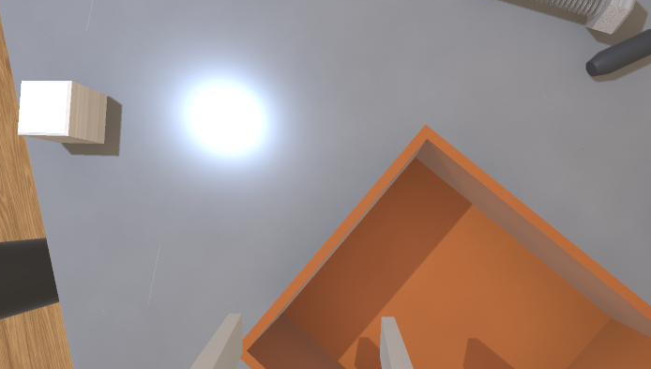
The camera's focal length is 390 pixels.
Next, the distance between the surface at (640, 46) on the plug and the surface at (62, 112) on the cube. 312 millimeters
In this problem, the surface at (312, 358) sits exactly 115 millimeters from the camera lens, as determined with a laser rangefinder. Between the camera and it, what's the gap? 115 millimeters
